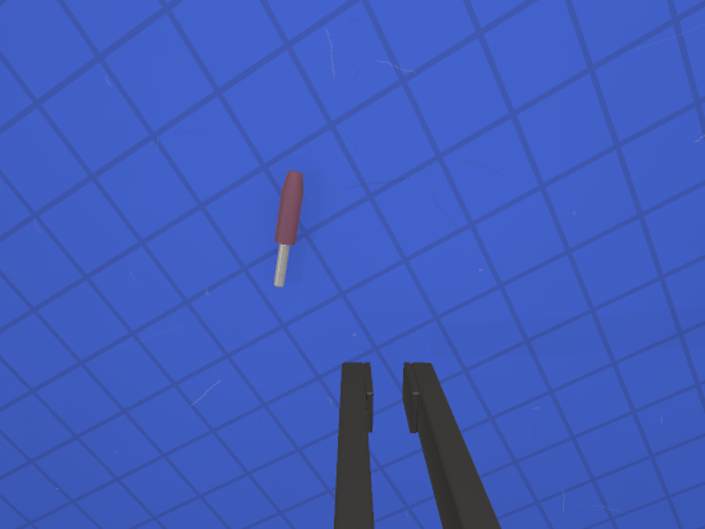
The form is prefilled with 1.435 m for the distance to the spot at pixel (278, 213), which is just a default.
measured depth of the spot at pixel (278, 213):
0.143 m.
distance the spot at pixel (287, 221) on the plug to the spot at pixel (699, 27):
0.152 m.
